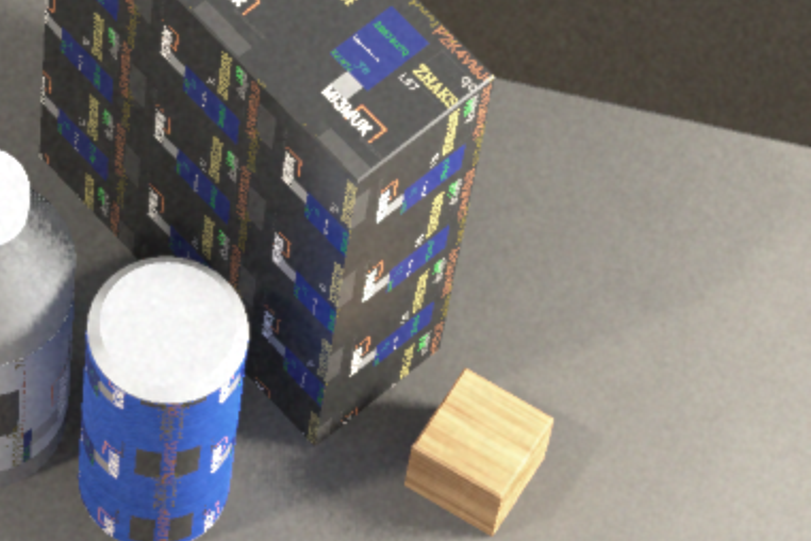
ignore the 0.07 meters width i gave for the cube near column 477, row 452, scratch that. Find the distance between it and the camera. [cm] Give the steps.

Physical size ≈ 3.9 cm
Edges: (429, 422), (526, 480)
Size in pixels = sqrt((526 - 429)^2 + (480 - 422)^2) = 113 px
Focal length ≈ 5270 px
Distance from the camera = focal length * physical size / size in pixels = 5270 * 3.9 / 113 = 181.9 cm
